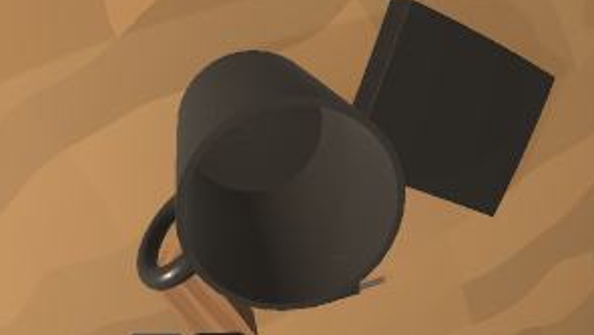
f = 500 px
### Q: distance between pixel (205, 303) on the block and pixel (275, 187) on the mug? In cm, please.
7.8cm.

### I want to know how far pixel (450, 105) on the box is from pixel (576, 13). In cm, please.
12.8cm.

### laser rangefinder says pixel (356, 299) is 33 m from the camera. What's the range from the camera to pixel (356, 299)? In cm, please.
About 33cm, going by the photo. Is 33 m a typo?

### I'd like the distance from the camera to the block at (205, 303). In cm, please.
27.2cm.

